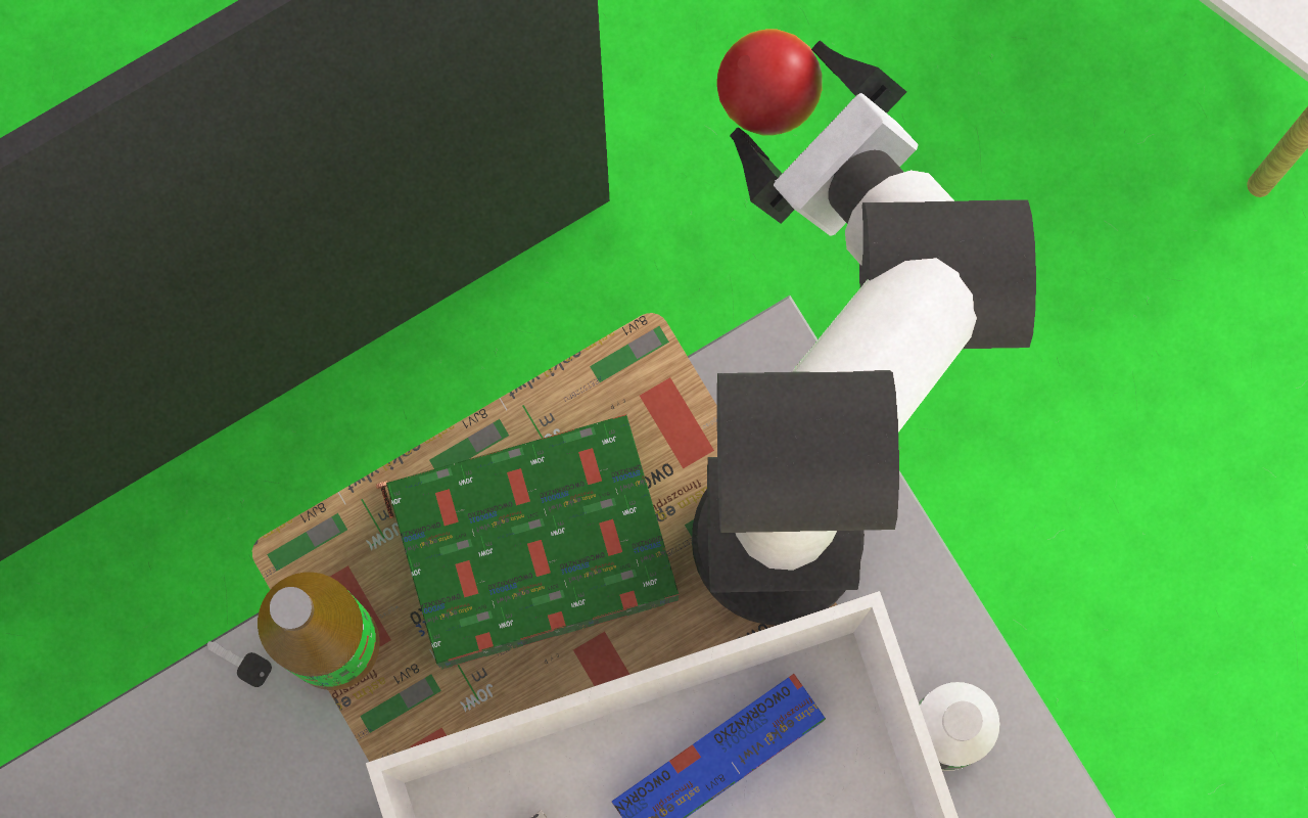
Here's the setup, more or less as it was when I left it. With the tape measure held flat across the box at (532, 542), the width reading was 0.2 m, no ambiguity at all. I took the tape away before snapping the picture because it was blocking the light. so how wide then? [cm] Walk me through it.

Real size = 20.0 cm, as given
So the width is 20.0 cm.
